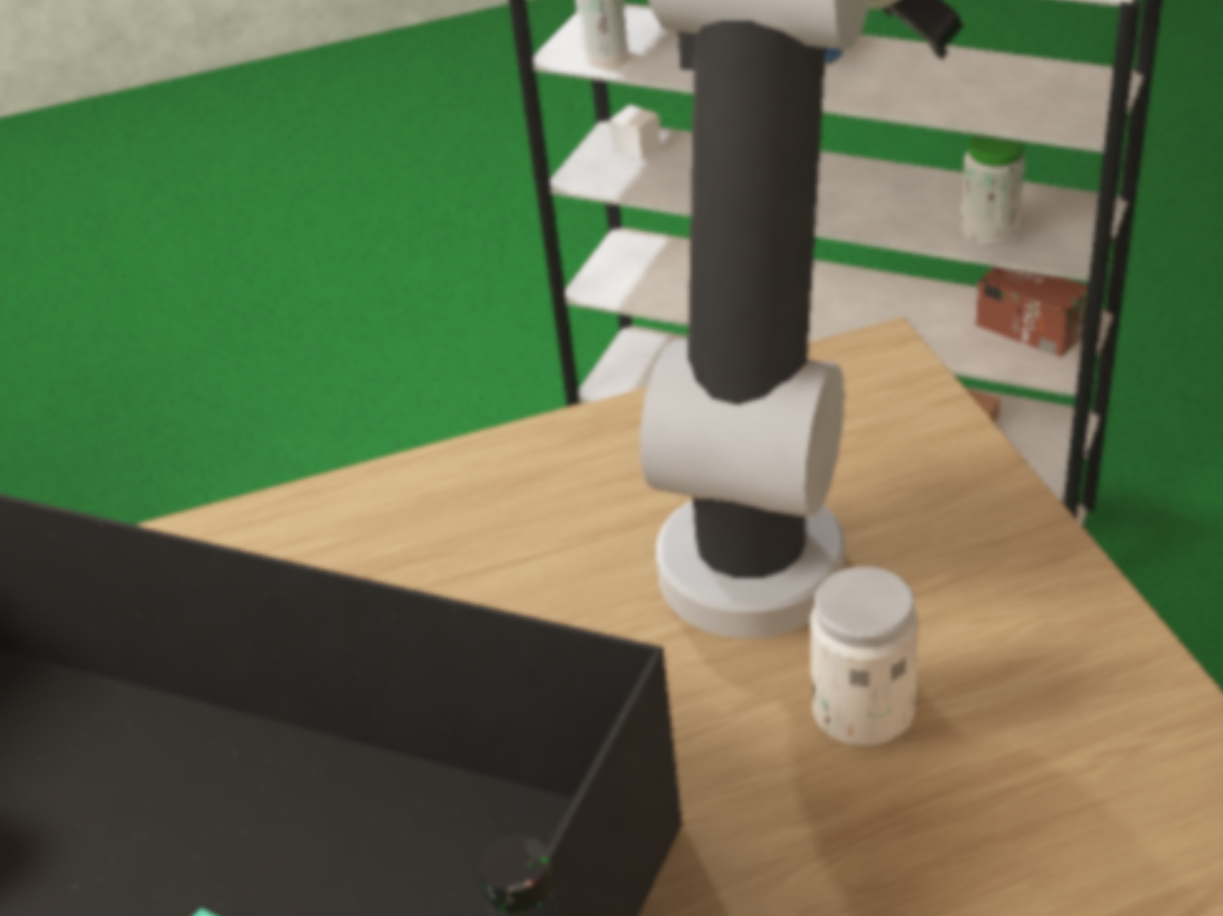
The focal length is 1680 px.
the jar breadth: 3 inches
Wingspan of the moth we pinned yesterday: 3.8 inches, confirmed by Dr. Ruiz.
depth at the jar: 43 inches
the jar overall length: 5 inches
